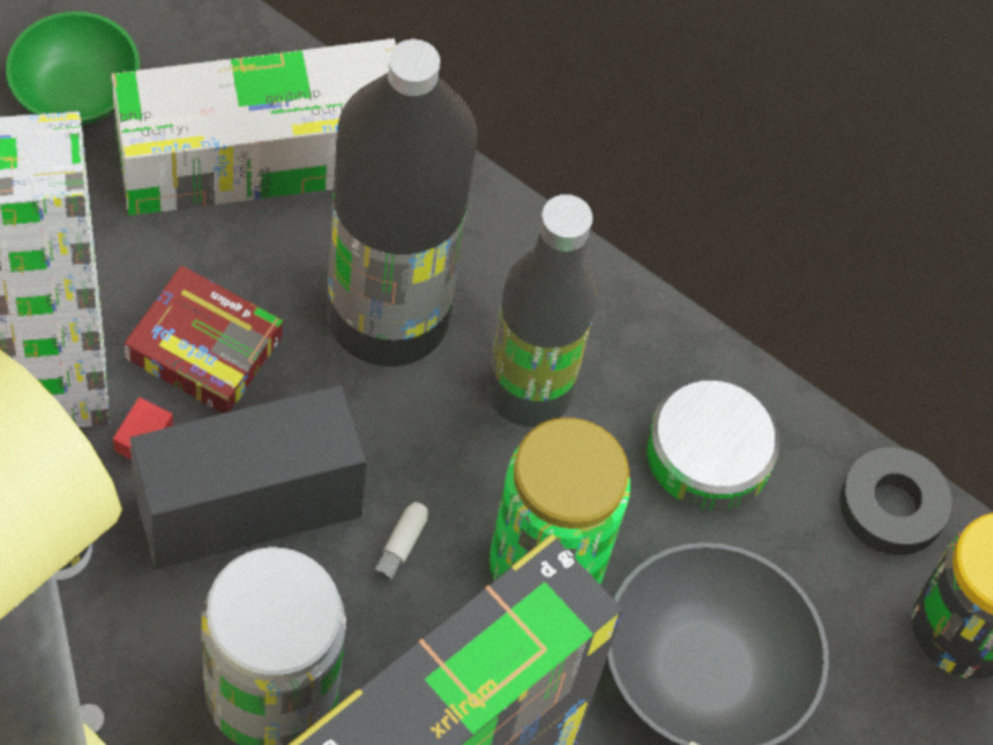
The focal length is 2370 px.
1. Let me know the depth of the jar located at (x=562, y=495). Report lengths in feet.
4.7 ft
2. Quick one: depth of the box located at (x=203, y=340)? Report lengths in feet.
5.4 ft
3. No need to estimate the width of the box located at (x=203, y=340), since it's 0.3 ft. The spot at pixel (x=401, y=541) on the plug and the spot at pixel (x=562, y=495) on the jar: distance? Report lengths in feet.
0.6 ft
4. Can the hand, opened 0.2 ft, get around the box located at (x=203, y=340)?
Nope
